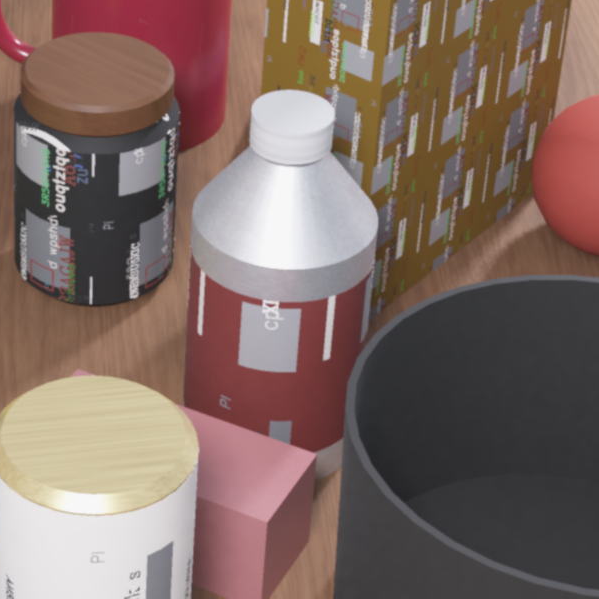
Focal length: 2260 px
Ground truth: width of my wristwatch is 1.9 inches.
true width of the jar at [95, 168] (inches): 2.7
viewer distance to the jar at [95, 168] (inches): 36.2
